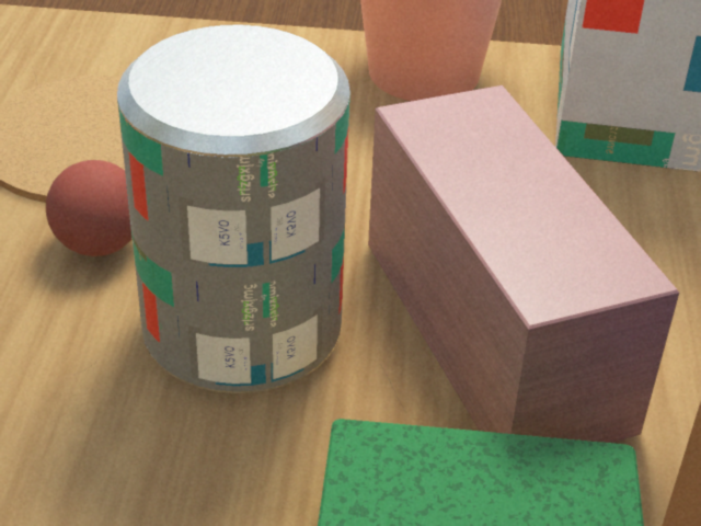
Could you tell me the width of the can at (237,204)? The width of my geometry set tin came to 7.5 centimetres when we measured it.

Looks like 7.1 centimetres.

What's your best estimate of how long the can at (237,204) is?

around 12.6 centimetres

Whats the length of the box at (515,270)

14.4 centimetres or so.

